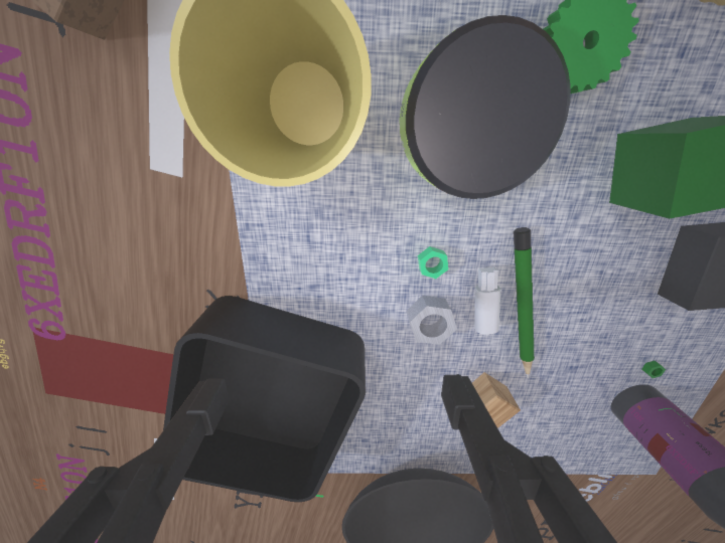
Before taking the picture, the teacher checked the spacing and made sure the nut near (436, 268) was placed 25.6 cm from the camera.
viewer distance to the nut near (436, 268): 25.6 cm
